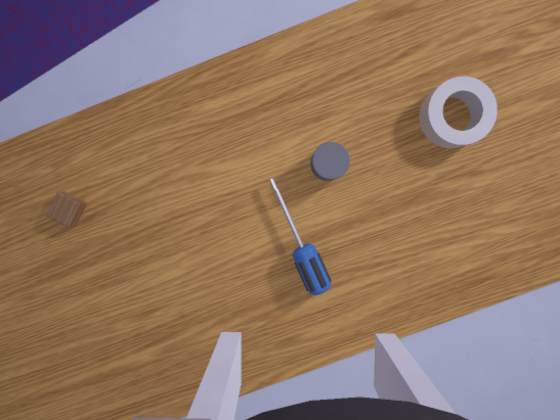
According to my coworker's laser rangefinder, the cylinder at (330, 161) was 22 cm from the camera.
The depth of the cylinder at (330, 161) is 22 cm.
